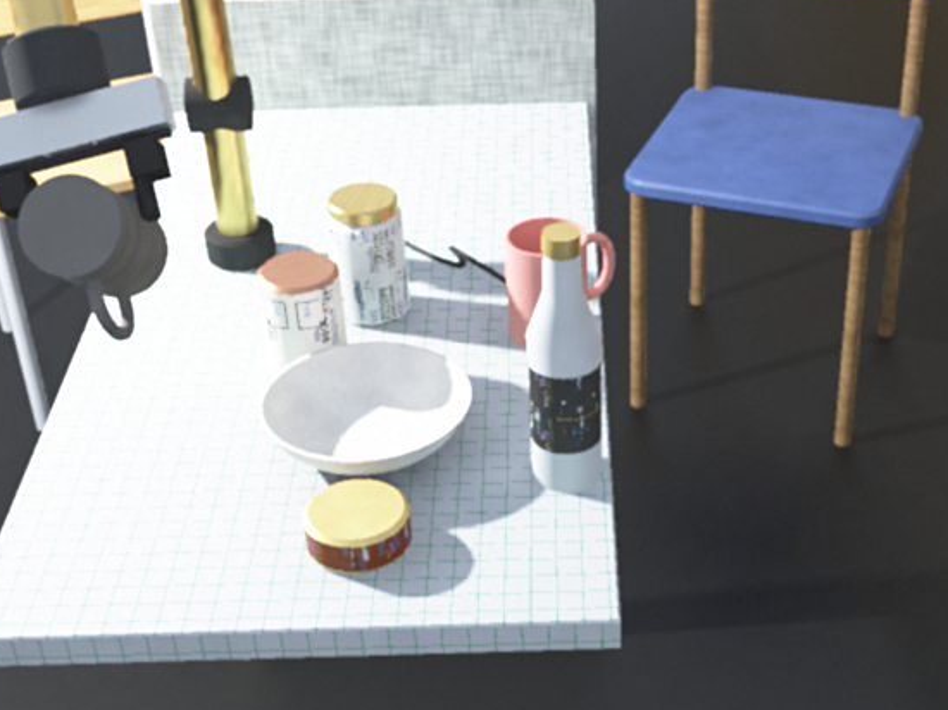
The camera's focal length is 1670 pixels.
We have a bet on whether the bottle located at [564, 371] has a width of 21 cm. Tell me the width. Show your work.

Depth ~ 133.2 cm
Endpoints: (528, 358), (600, 356)
Size in the image = sqrt((600 - 528)**2 + (358 - 356)**2) = 72 px
Real size = depth * size in the image / focal length = 133.2 * 72 / 1670 = 5.7 cm
